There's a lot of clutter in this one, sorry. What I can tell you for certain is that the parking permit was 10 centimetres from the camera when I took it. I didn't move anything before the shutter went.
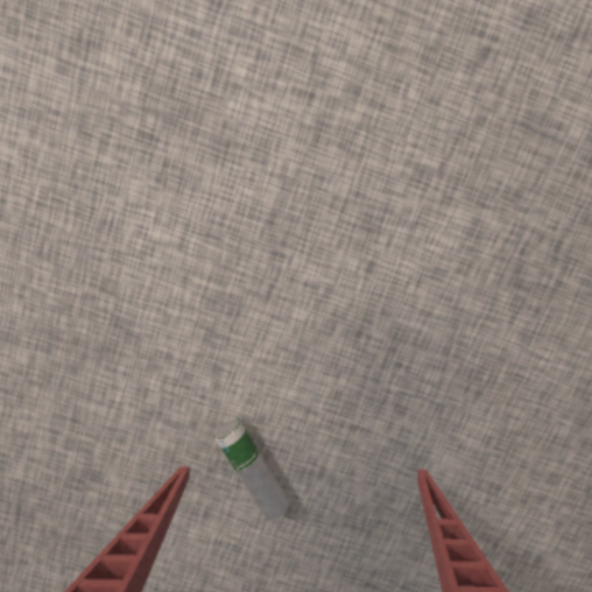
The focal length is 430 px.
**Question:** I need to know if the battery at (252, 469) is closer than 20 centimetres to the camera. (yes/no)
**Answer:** no

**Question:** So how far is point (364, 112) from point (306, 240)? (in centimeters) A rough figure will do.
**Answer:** ~8 centimetres

